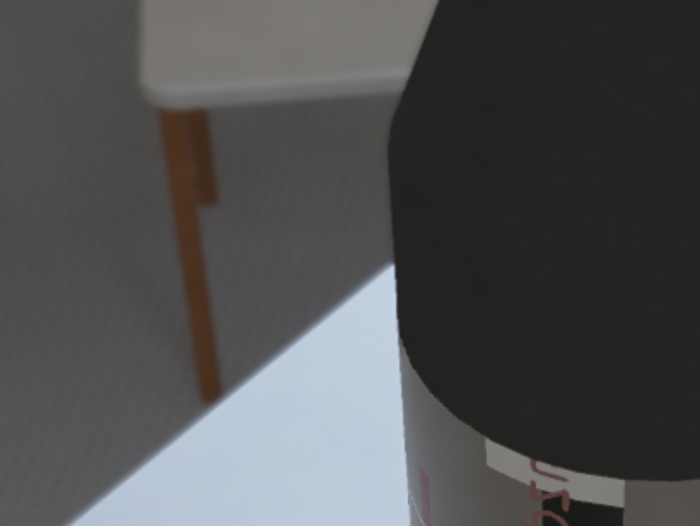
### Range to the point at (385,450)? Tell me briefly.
Approximately 405 mm.

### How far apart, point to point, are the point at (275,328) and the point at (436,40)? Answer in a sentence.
It's about 2510 mm.

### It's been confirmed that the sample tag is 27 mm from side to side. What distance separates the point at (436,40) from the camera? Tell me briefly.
Roughly 233 mm from the viewpoint.

